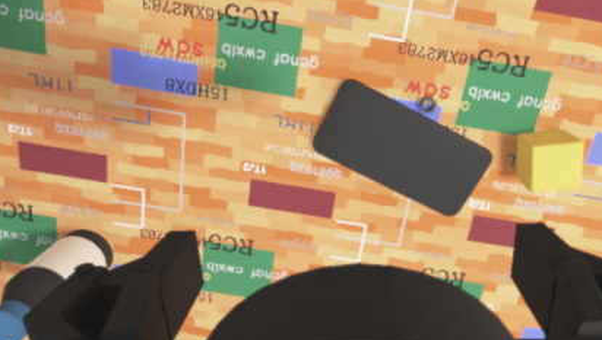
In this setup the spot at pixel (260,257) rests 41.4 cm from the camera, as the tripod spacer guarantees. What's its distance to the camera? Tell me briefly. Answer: The camera is 41.4 cm from the spot at pixel (260,257).
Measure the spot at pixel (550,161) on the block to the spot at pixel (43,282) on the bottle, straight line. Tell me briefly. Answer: 37.4 cm
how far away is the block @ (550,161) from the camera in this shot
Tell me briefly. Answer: That's 31.9 cm.
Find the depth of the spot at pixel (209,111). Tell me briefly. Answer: 37.6 cm.
